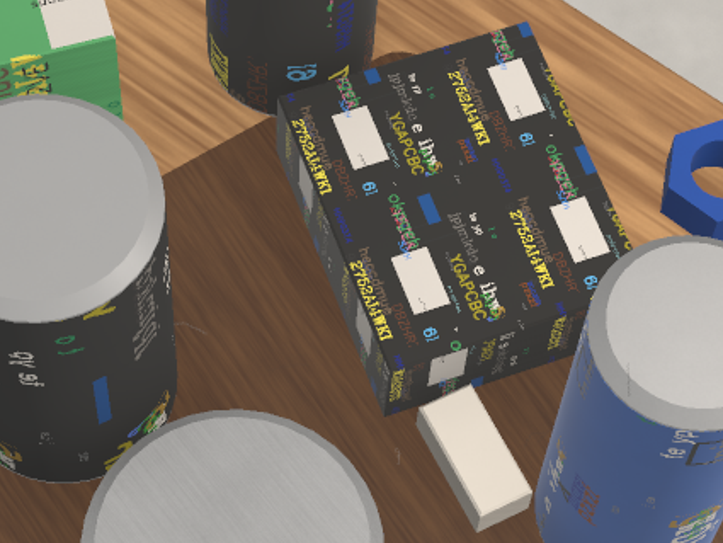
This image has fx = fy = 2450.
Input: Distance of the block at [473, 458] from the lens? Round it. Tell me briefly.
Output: I'd say 28 in.
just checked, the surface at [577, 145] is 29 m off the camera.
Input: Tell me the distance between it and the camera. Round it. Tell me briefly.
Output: 29 m can't be right. It looks like about 29 in.
